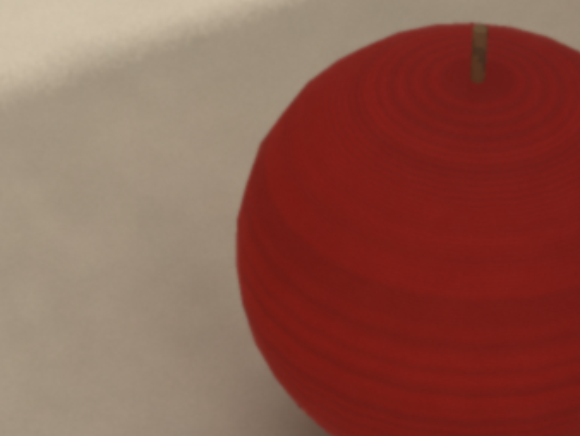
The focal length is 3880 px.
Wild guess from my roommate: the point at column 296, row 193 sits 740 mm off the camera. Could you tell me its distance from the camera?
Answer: 638 mm from the camera.
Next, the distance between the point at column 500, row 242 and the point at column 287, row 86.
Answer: About 142 mm apart.
